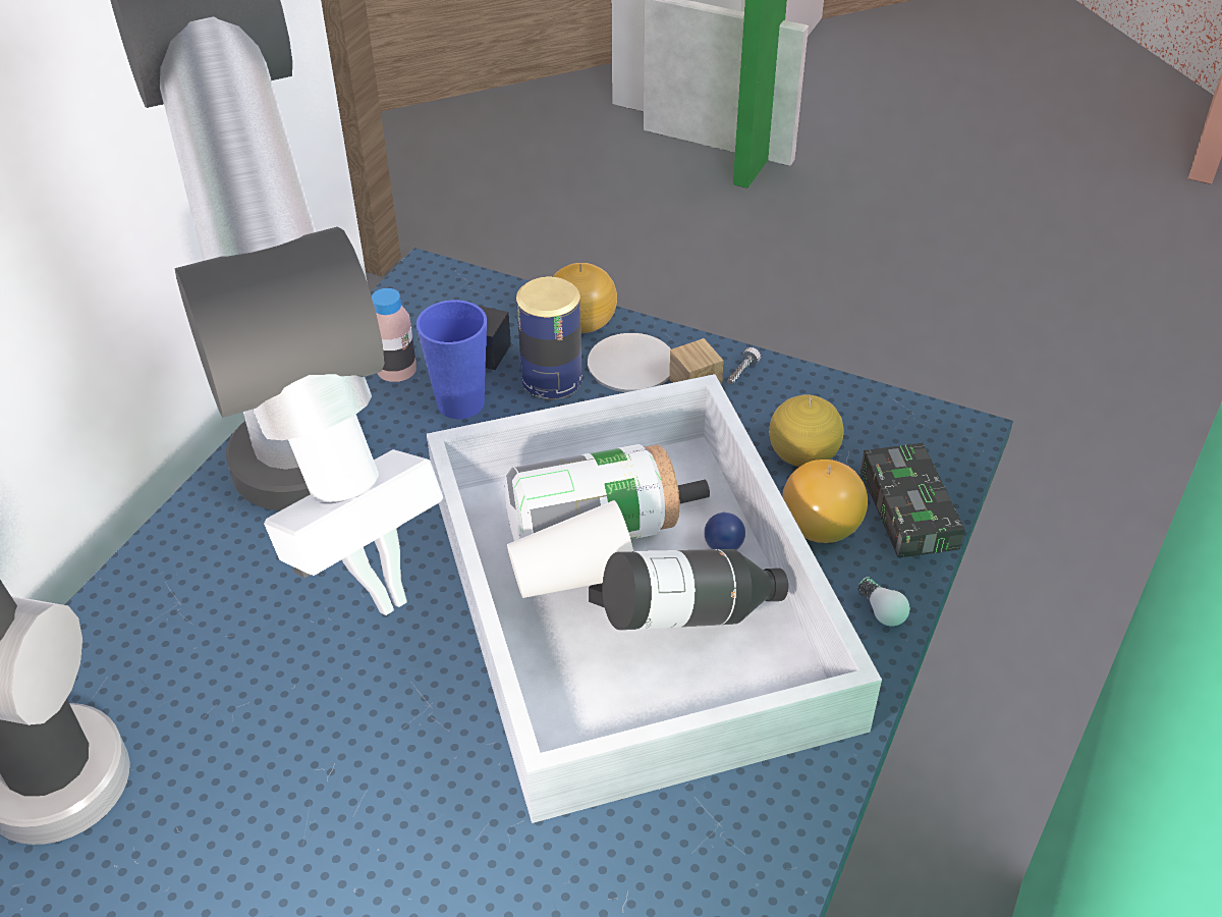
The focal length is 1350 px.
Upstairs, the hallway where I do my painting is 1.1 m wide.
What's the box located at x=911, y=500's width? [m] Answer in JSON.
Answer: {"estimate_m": 0.07}
